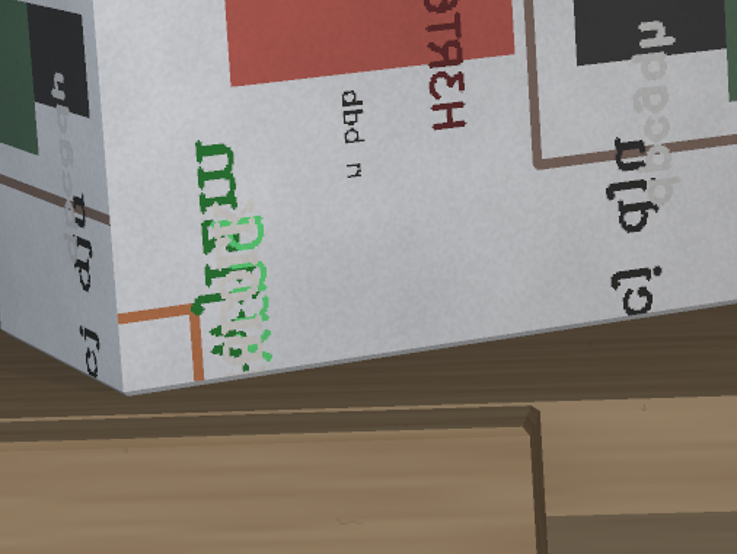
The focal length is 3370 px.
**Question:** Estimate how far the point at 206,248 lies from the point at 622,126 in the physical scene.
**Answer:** Roughly 6.6 centimeters.

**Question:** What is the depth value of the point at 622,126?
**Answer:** 48.6 centimeters or so.

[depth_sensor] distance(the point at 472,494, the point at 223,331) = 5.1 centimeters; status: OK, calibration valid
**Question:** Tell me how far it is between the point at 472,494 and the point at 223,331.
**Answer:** It comes to 5.1 centimeters.

